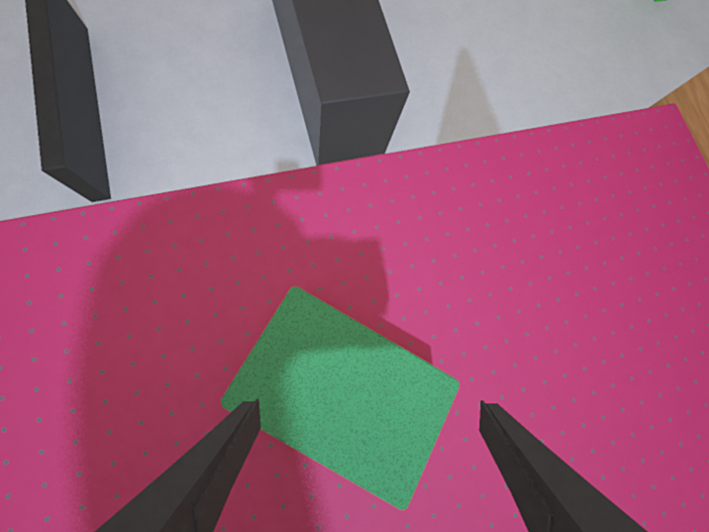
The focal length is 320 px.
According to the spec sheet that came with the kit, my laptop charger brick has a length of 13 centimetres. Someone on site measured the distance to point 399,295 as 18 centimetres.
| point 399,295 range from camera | 18 centimetres. |
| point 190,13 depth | 103.9 centimetres. |
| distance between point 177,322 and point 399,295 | 11.6 centimetres. |
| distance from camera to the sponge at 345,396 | 13.4 centimetres. |
